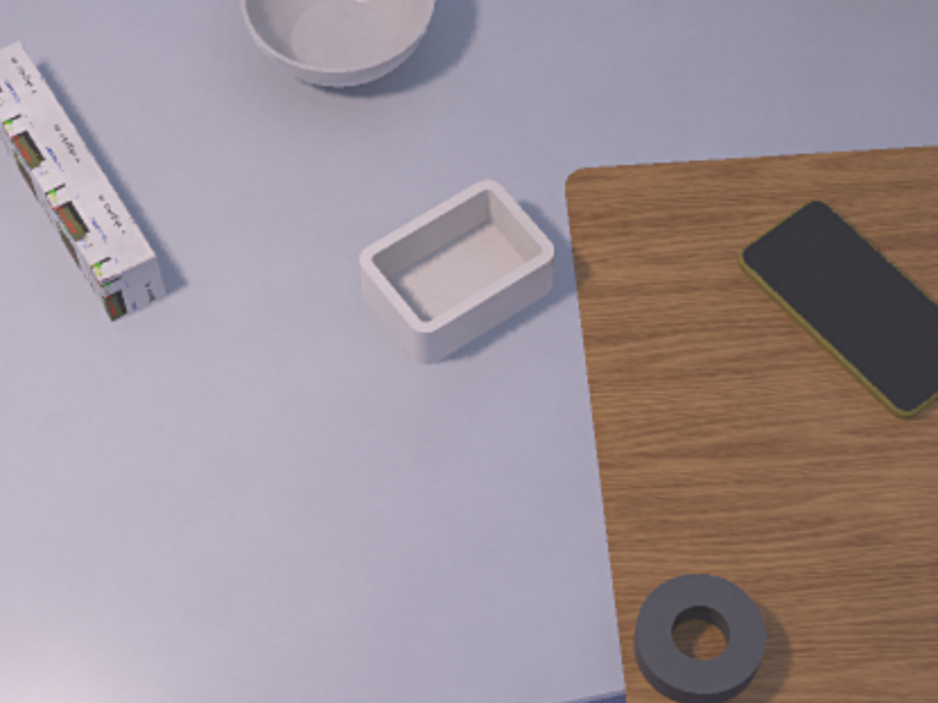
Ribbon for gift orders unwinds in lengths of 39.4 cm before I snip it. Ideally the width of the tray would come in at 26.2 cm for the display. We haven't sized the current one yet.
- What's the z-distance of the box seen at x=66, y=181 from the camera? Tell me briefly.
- 120.5 cm or so.
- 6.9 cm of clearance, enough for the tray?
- No.
